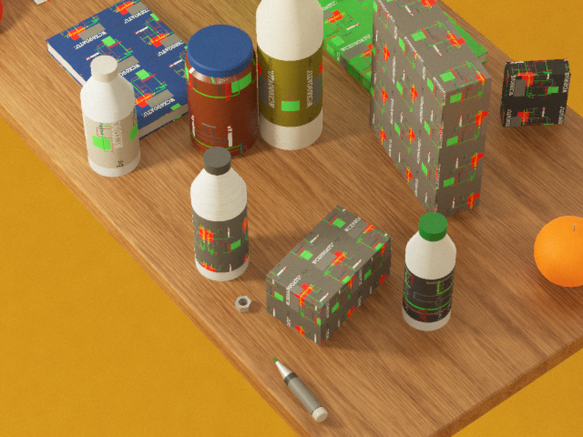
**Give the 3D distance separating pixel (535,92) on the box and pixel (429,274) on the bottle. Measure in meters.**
0.3 m

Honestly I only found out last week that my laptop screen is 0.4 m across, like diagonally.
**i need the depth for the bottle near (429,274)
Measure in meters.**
2.1 m

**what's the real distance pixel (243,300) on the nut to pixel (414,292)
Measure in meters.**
0.2 m

